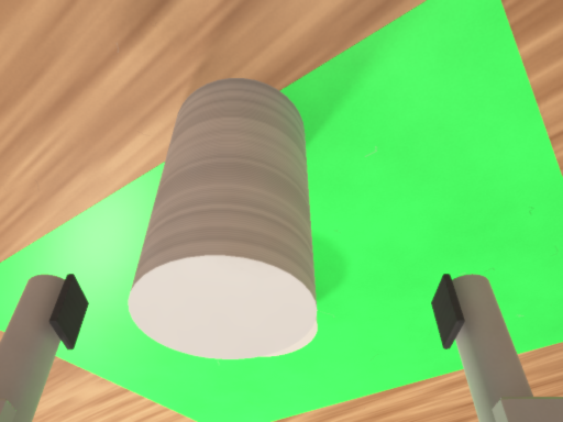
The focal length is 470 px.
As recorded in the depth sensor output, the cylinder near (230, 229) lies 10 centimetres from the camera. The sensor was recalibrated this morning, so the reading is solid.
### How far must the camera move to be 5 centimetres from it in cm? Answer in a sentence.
It works out to 5 centimetres.

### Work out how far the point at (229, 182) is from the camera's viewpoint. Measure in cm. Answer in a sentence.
That's 11 centimetres.

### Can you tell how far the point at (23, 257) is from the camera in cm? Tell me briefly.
21 centimetres.

